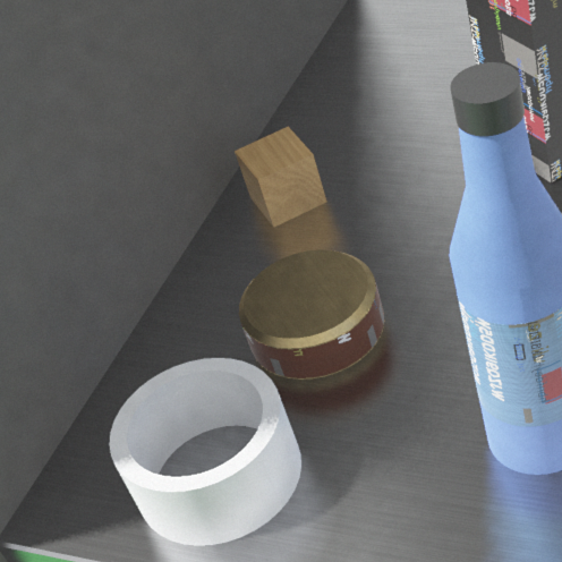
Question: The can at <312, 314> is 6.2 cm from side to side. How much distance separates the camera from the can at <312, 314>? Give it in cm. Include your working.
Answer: True size ~ 6.2 cm (from the question)
Edges: (246, 336), (377, 292)
Size in pixels = sqrt((377 - 246)**2 + (336 - 292)**2) = 138 px
Focal length ~ 1270 px
Depth = focal length * true size / size in pixels = 1270 * 6.2 / 138 = 57.1 cm
